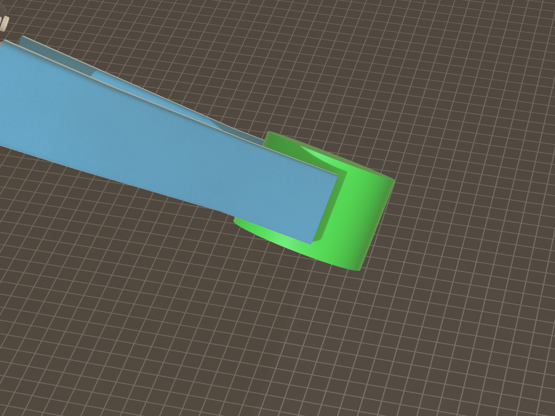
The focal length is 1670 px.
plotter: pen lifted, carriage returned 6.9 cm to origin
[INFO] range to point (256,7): 228.8 cm
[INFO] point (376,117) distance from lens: 209.2 cm
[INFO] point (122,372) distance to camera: 175.6 cm
